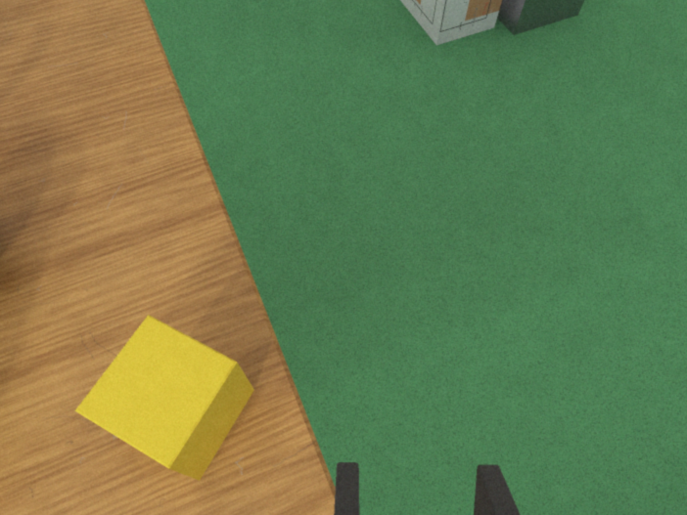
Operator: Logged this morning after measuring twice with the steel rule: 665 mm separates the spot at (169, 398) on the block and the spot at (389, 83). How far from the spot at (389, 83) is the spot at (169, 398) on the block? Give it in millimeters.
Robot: 665 mm.
